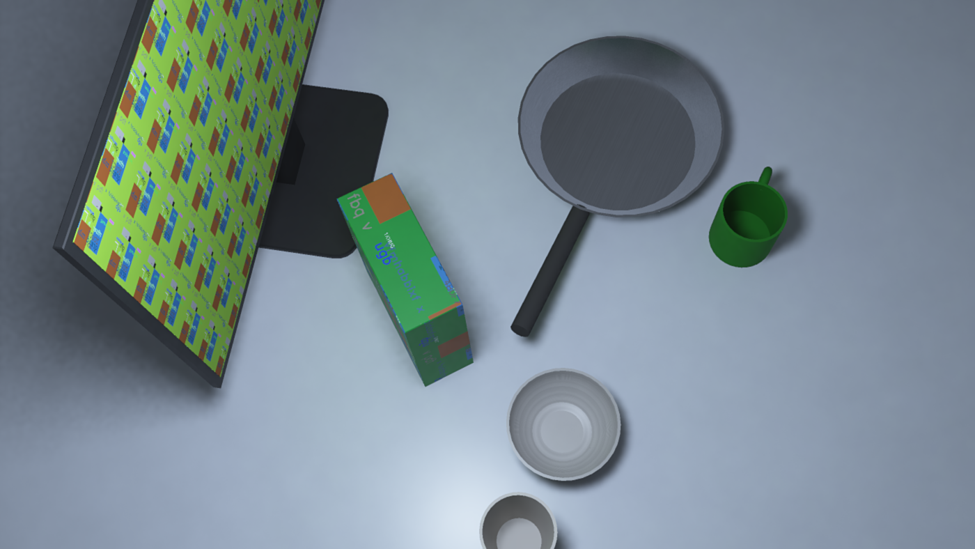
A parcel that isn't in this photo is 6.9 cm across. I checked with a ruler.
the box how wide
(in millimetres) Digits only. 65
